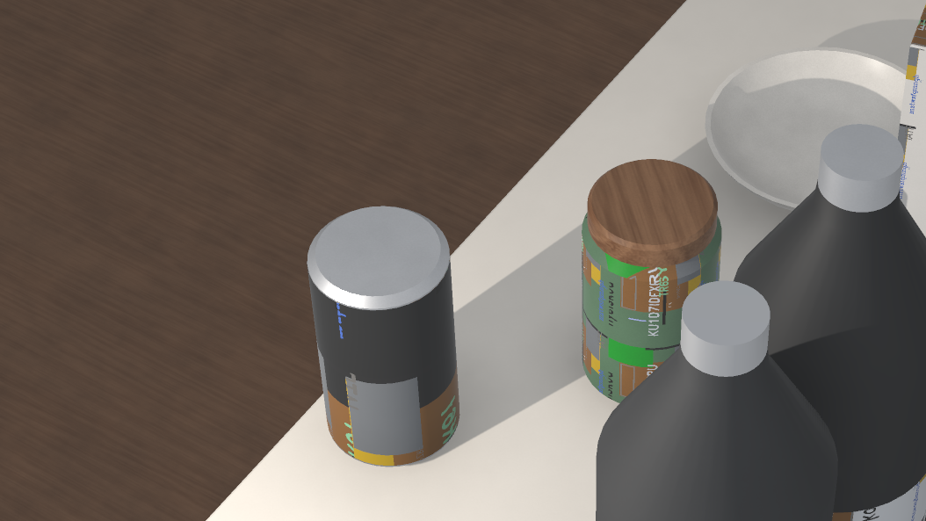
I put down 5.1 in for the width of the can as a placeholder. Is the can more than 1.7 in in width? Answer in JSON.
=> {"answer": true}
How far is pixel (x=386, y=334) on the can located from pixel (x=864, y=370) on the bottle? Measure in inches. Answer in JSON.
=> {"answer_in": 10.9}
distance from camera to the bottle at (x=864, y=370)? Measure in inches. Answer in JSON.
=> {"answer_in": 34.4}
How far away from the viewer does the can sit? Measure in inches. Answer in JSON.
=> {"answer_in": 42.2}
